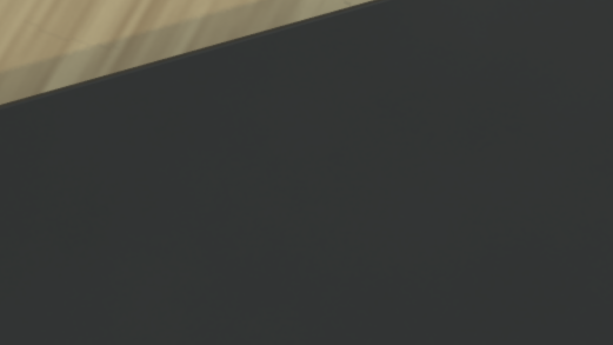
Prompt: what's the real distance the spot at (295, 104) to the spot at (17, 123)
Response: 0.042 m

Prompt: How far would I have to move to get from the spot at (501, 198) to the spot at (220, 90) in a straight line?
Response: 0.046 m

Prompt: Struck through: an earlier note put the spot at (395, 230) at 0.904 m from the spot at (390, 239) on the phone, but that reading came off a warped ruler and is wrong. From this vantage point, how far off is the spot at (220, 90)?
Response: 0.379 m

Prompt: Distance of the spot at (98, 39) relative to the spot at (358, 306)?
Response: 0.067 m

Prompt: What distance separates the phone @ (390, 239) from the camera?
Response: 0.365 m

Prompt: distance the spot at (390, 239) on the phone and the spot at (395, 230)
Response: 0.002 m

